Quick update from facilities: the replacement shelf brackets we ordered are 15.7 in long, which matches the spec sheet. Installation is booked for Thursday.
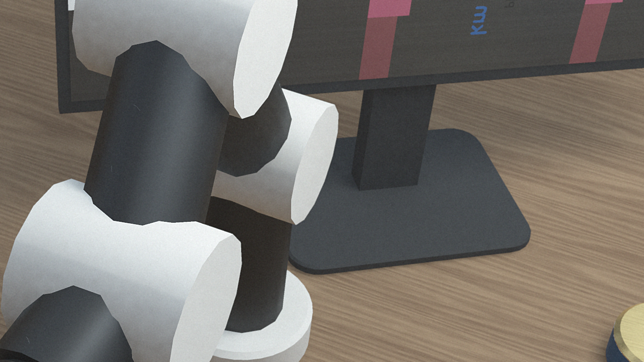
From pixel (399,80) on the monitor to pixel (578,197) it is 9.2 in.
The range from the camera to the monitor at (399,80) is 41 in.
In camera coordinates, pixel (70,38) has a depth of 36.6 in.
